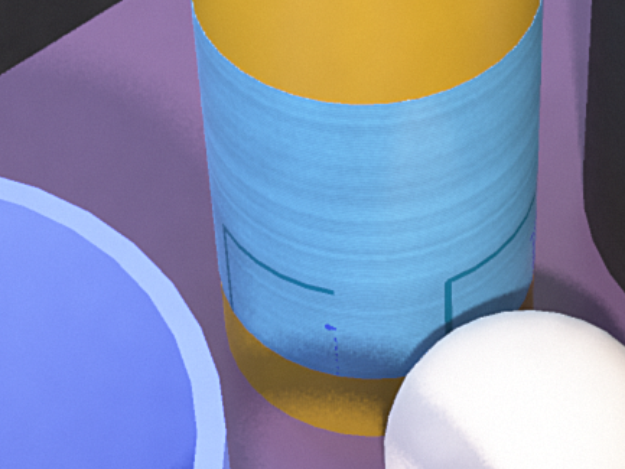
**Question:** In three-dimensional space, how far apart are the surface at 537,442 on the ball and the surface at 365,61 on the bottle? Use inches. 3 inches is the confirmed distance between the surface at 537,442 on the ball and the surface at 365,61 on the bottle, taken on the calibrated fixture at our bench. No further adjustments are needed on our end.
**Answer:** 3 inches.

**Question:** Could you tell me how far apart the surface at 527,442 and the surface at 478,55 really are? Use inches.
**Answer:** 2.8 inches.

